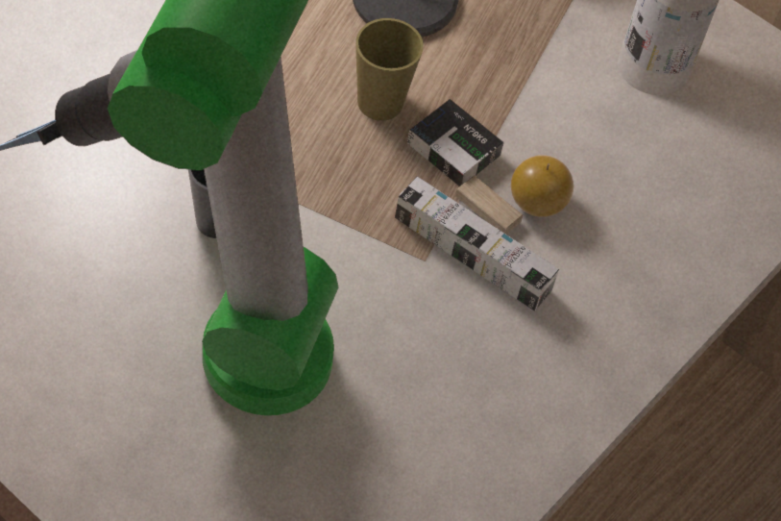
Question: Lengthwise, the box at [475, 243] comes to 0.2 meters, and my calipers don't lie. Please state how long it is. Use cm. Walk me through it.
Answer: True size = 20.0 cm (given)
There's nothing to calculate: the length is 20.0 cm.
